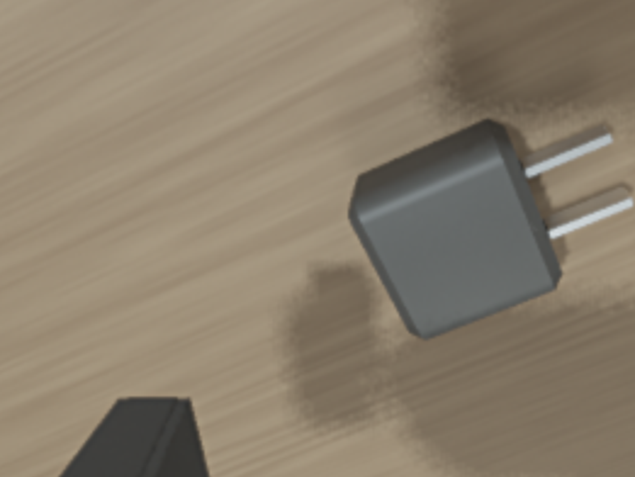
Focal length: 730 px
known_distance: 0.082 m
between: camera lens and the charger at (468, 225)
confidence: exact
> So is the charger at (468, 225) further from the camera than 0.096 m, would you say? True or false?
false
